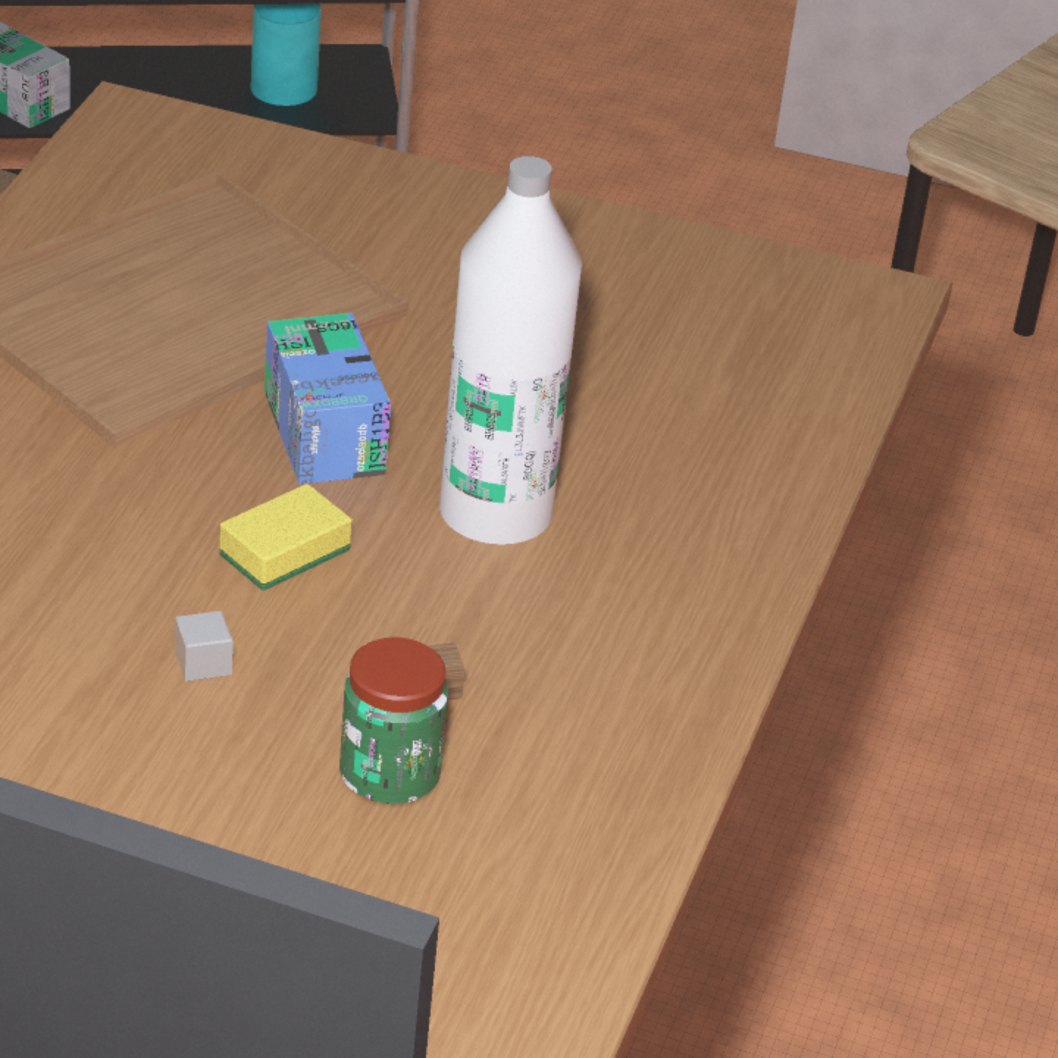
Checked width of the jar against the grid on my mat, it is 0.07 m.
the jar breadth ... 0.07 m.
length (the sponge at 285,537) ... 0.09 m.
